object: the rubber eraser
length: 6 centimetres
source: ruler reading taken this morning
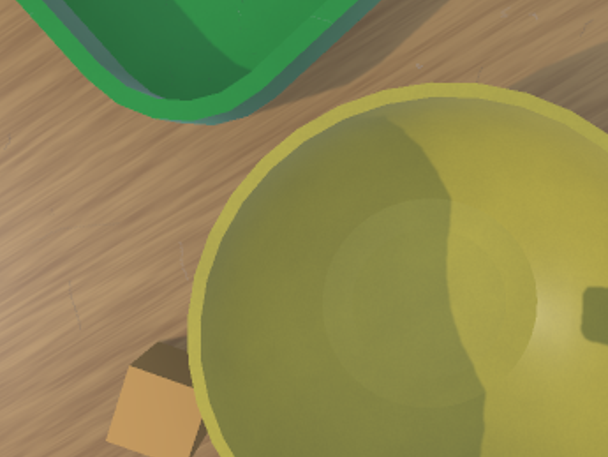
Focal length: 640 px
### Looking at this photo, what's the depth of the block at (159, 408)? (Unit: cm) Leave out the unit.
17.8

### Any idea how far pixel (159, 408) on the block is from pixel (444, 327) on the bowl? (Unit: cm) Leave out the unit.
8.4

